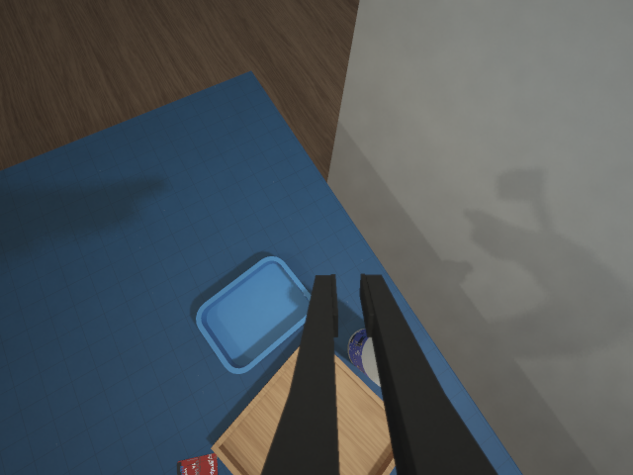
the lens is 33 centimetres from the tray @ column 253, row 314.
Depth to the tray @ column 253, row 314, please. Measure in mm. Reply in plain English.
That's given as 330 millimetres.
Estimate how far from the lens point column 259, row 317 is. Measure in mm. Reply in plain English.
That's 329 millimetres.
